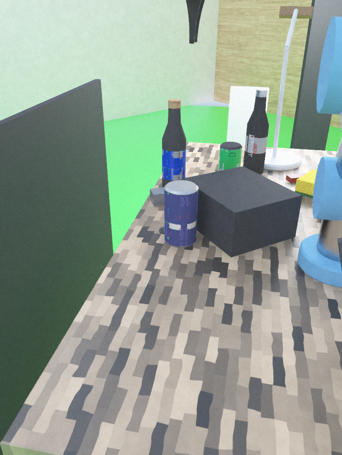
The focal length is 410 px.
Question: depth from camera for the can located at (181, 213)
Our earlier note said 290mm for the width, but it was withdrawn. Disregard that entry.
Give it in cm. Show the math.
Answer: True span: about 6.4 cm
Edge pixels: (164, 213), (197, 213)
Apparent span = 197 - 164 = 33 px
Distance from the camera = focal length * true span / apparent span = 410 * 6.4 / 33 = 79.5 cm
